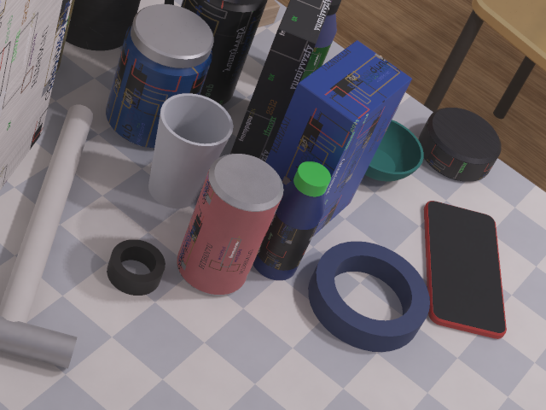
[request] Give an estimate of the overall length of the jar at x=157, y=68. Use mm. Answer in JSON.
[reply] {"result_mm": 138}
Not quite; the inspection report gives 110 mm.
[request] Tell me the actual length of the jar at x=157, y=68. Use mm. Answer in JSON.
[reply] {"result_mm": 110}
